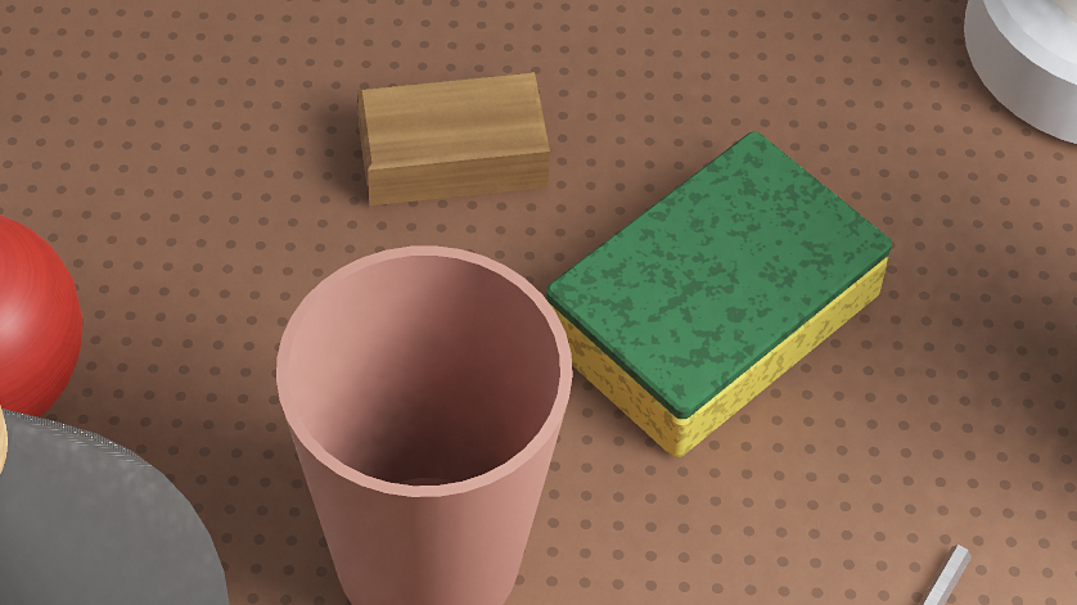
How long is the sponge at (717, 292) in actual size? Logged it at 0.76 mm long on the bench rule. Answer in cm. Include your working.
0.76 mm can't be right, so I'll go by the picture.
Depth: about 71.5 cm
Opposite edges: (596, 386), (832, 192)
Span in pixels = sqrt((832 - 596)^2 + (386 - 192)^2) = 306 px
Focal length: about 2420 px
True span = depth * span in pixels / focal length = 71.5 * 306 / 2420 = 9.0 cm
